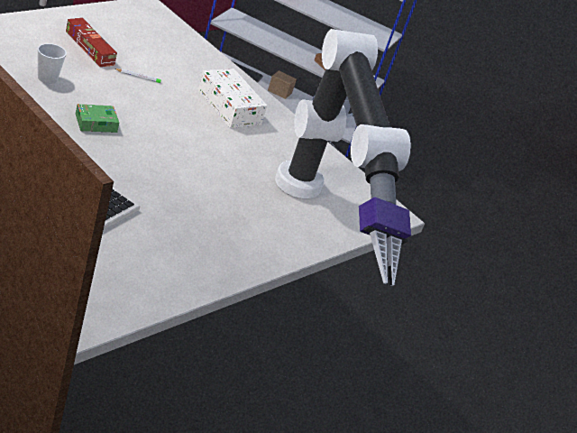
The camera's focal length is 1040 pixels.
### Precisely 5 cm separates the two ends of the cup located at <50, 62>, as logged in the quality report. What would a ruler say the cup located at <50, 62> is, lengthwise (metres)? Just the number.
0.05

